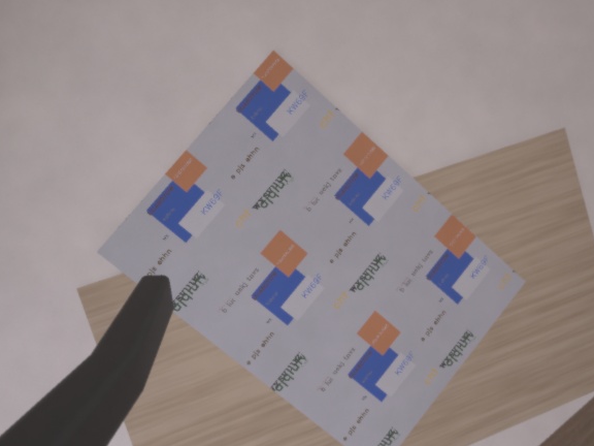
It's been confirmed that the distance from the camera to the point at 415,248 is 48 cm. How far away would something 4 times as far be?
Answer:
That would be 192 cm.
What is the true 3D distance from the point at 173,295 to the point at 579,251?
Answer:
45 cm
